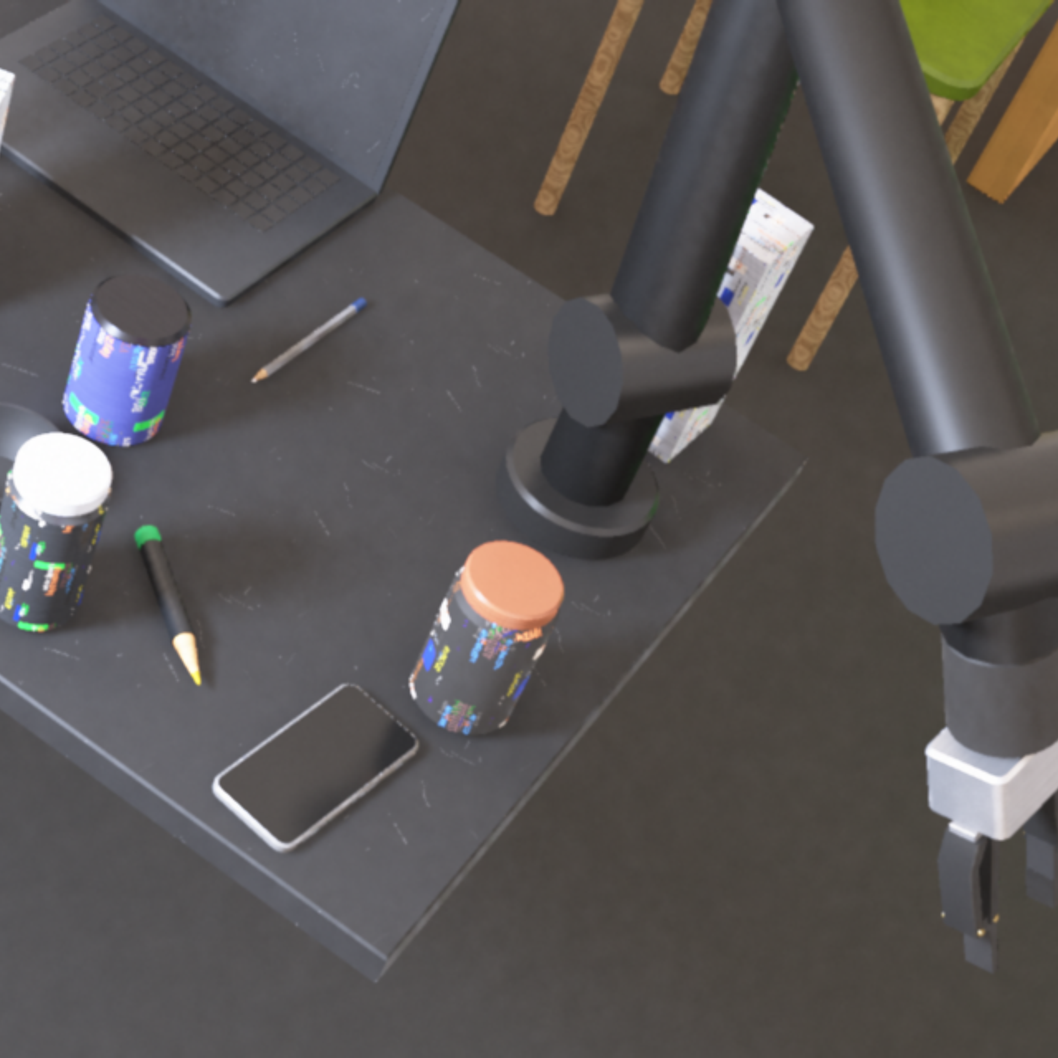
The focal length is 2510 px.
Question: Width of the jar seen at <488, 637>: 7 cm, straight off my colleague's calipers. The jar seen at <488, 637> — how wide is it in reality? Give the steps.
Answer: True size ≈ 7.0 cm (your figure)
No estimate is needed, so the answer is 7.0 cm.
